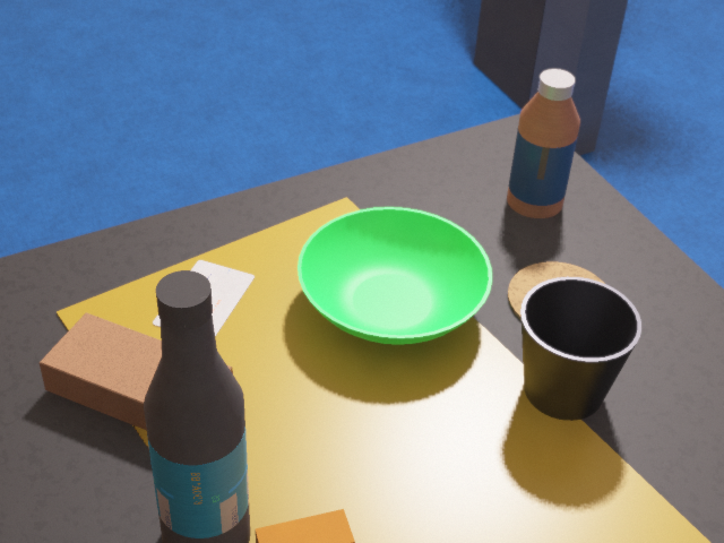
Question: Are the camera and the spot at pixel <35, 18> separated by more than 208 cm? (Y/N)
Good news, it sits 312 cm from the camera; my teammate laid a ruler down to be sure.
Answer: Y

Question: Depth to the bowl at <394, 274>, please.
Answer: about 117.6 cm

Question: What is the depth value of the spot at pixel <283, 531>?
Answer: about 90.7 cm

